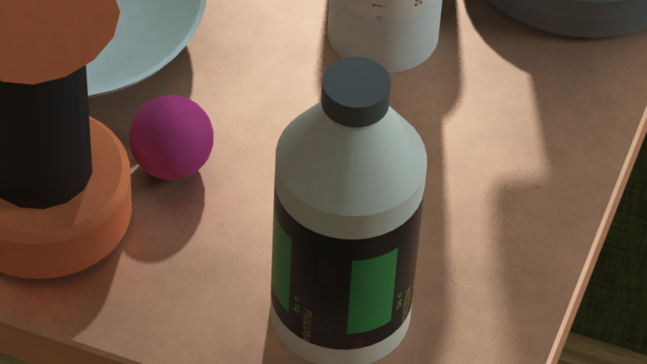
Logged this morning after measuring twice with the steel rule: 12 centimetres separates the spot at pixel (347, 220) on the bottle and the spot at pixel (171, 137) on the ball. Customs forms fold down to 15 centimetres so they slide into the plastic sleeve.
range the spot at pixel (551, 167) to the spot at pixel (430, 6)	8 centimetres
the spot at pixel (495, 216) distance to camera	91 centimetres
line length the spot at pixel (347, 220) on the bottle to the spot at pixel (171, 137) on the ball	12 centimetres
